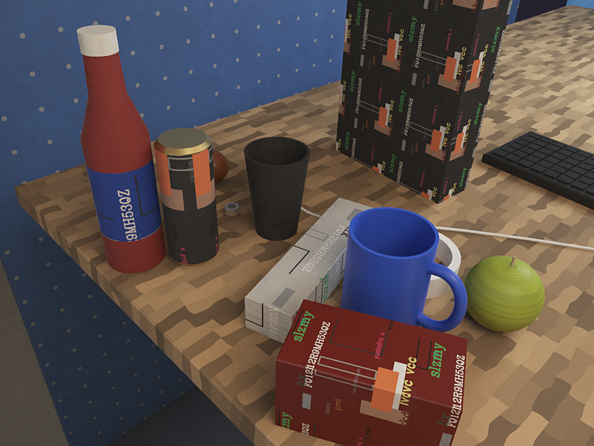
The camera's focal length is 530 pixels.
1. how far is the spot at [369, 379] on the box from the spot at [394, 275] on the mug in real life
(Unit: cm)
9.9
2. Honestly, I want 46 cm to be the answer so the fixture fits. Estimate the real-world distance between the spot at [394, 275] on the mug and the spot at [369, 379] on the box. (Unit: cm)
9.9
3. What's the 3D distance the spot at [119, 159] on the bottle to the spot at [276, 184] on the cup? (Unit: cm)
15.5
